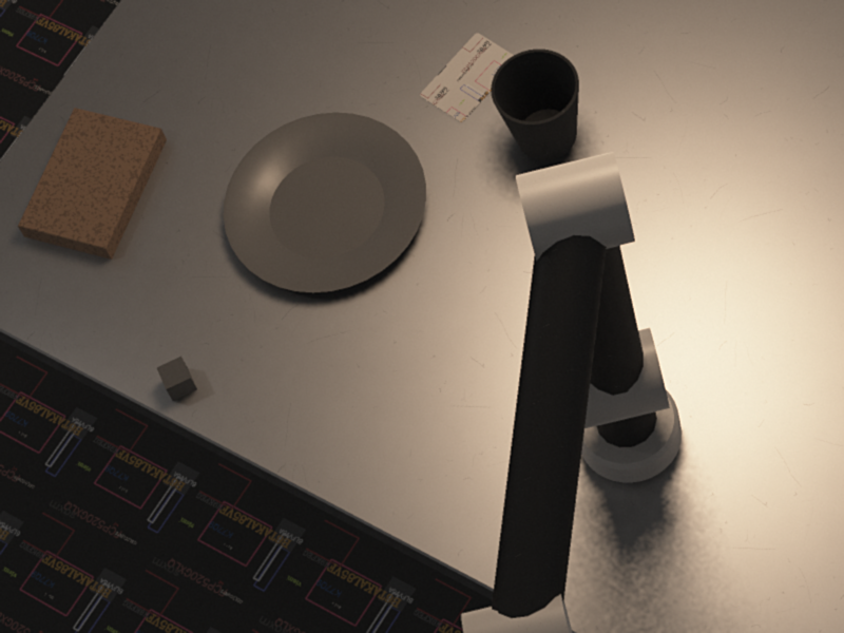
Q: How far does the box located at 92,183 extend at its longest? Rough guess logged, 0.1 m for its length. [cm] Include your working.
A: Depth ≈ 254.6 cm
Endpoints: (63, 246), (121, 119)
Size in pixels = √((121 − 63)² + (246 − 119)²) = 140 px
Focal length ≈ 2690 px
Real size = depth × size in pixels / focal length = 254.6 × 140 / 2690 = 13.3 cm
